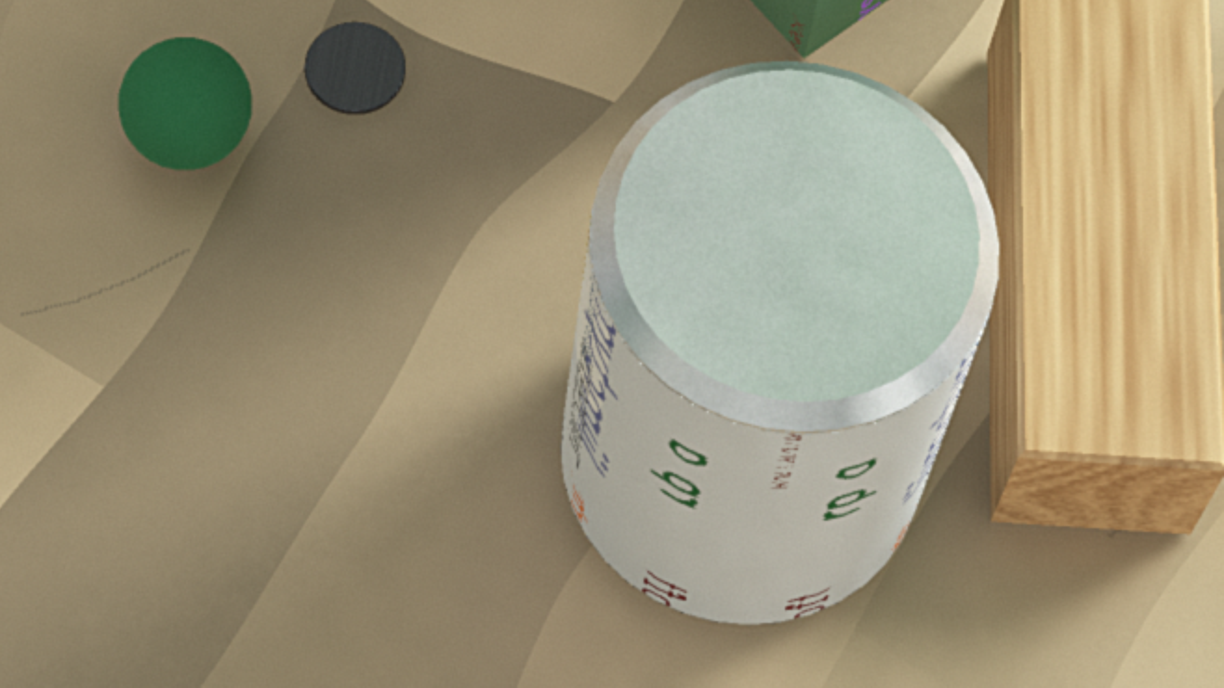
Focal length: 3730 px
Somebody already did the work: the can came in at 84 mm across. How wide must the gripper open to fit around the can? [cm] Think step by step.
Physical size = 8.4 cm (as stated)
Answer: 8.4 cm
